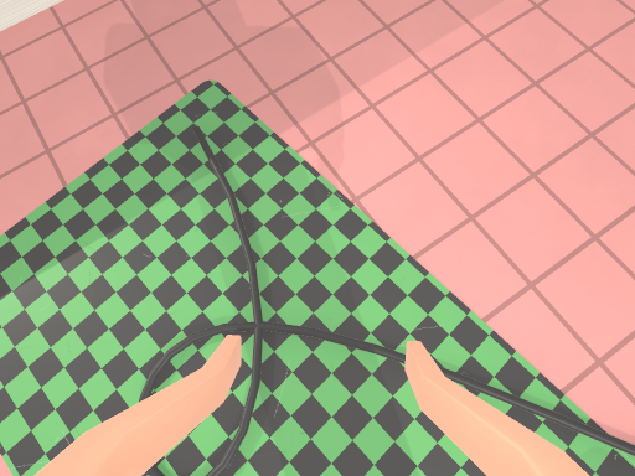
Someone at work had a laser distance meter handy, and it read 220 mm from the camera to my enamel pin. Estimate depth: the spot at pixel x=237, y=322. Roughly 241 mm.
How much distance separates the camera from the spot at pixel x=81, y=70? Roughly 320 mm.
